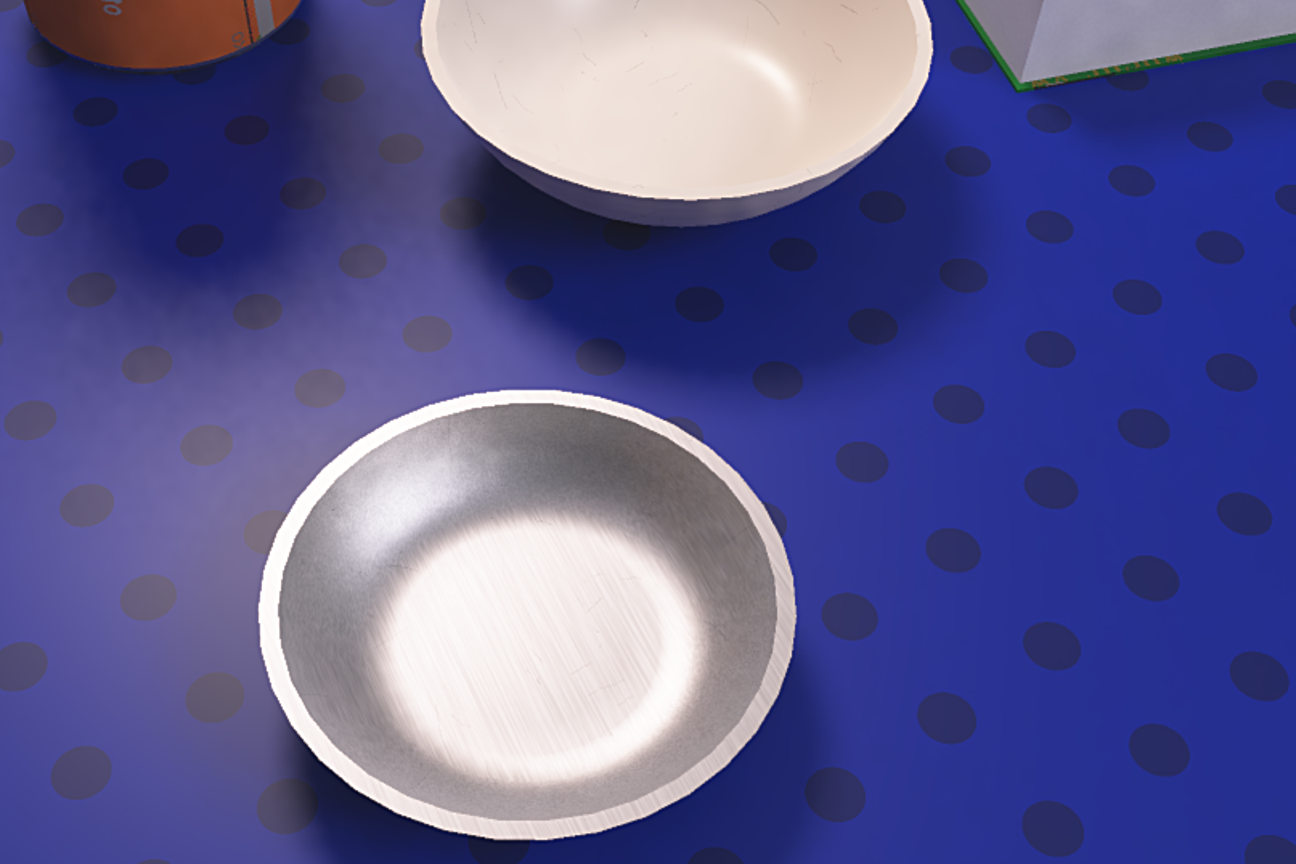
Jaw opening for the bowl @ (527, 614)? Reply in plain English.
The bowl @ (527, 614): about 8.6 centimetres.
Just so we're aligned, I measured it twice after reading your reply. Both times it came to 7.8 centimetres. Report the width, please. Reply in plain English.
That's given as 7.8 centimetres.
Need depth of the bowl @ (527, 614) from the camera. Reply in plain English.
The depth is 25.5 centimetres.
